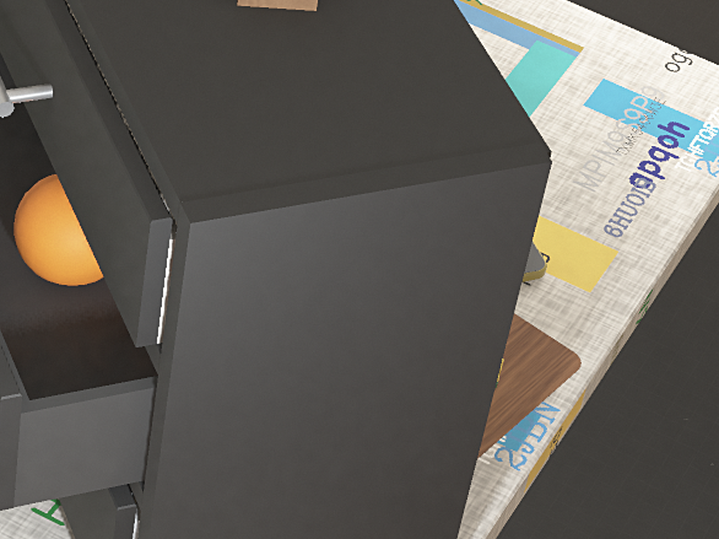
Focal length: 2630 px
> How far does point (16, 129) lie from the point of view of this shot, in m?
1.7
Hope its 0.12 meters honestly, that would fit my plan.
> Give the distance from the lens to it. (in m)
1.7
